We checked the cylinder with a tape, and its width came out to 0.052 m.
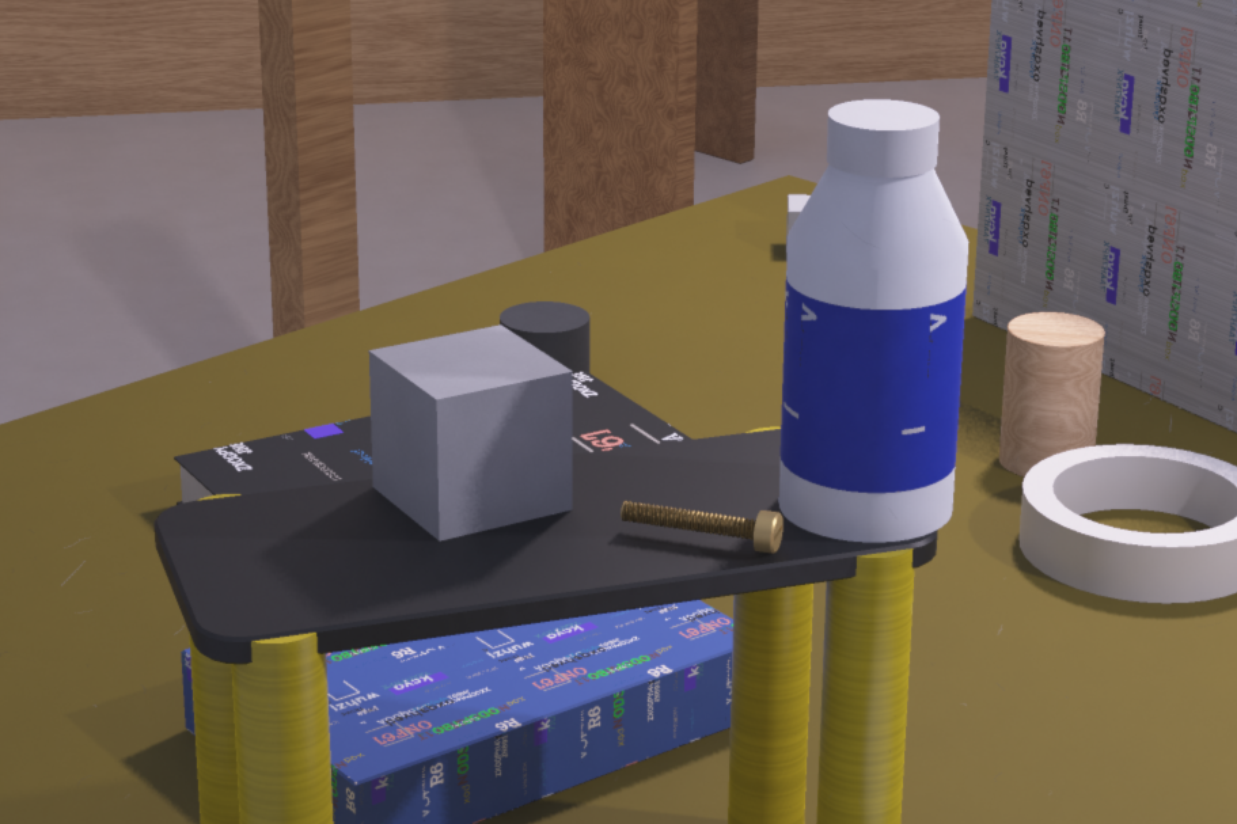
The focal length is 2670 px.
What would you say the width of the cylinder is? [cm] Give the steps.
True size = 5.2 cm (given)
So the width is 5.2 cm.
